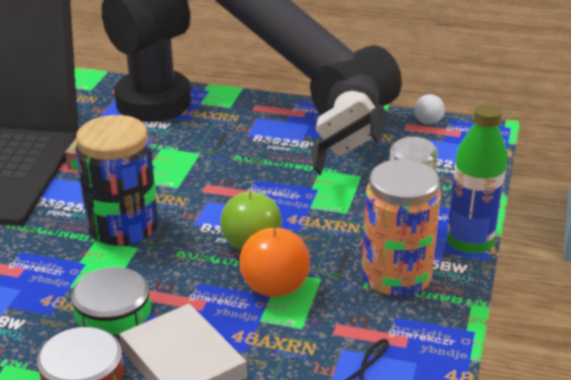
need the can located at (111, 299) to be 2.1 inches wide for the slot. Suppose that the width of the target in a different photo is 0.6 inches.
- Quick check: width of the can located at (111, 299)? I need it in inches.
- Something like 3.2 inches.
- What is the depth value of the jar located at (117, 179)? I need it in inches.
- 44.5 inches.
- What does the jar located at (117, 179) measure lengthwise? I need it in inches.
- I make the jar located at (117, 179) about 6.1 inches.
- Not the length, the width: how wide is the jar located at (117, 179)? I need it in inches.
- Roughly 3.4 inches.
